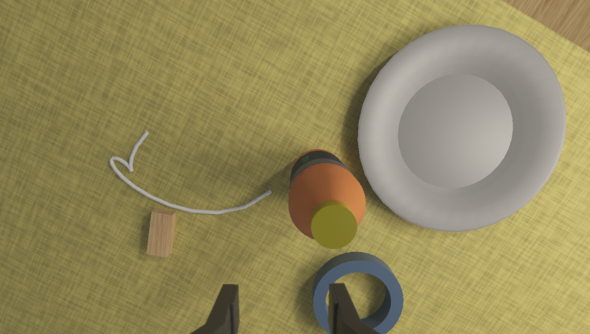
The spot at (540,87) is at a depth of 358 mm.
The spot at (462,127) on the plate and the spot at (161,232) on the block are 361 mm apart.
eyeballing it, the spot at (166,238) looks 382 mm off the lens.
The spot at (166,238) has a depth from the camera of 388 mm.
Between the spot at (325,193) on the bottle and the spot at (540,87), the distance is 285 mm.
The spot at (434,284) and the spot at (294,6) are 363 mm apart.
